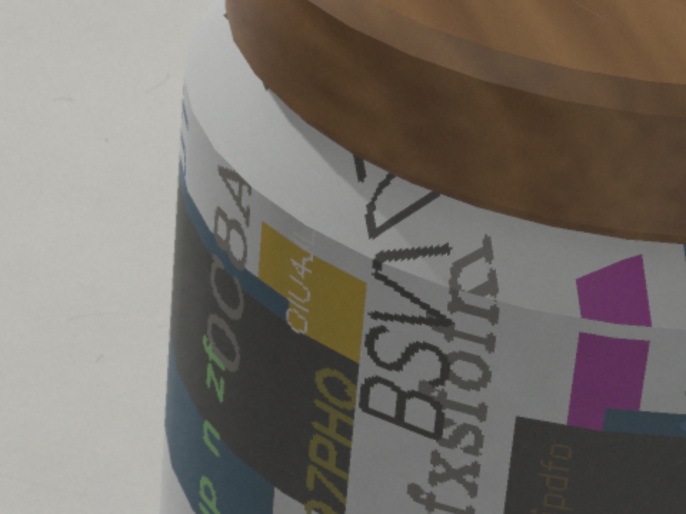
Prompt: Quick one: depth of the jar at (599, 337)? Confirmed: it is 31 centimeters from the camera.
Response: Using the given value, 31 centimeters.

